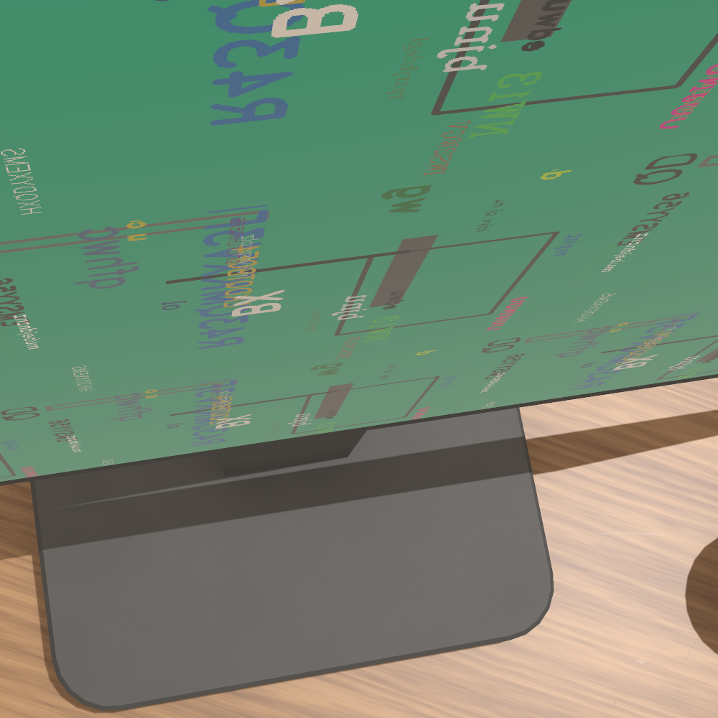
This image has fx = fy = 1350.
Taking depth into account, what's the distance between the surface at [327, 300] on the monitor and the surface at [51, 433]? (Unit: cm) 12.4 centimeters
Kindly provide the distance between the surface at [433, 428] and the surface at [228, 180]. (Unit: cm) 40 centimeters
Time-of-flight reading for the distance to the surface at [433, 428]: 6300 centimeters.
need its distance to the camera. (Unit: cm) I think there's been a mix-up: it looks like 60.8 centimeters, not 6300 centimeters.
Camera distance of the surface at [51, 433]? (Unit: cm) 38.5 centimeters
